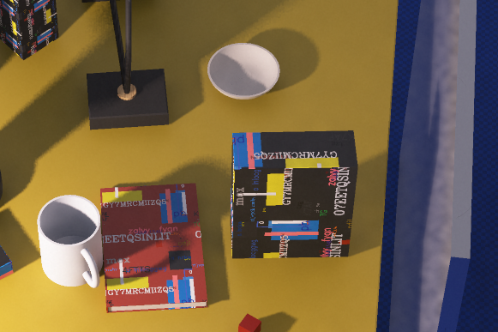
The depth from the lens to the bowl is 2.6m.
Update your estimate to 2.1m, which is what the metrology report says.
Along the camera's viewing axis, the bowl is 2.1m out.
